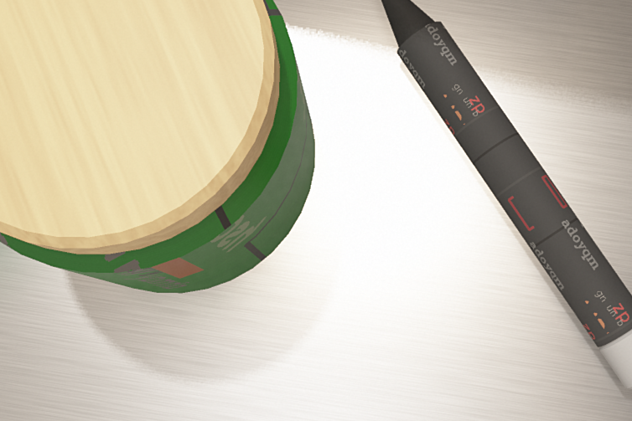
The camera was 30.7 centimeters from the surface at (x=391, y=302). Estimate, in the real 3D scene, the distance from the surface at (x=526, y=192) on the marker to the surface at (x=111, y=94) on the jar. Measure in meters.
0.142 m
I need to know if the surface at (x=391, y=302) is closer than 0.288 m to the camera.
nope
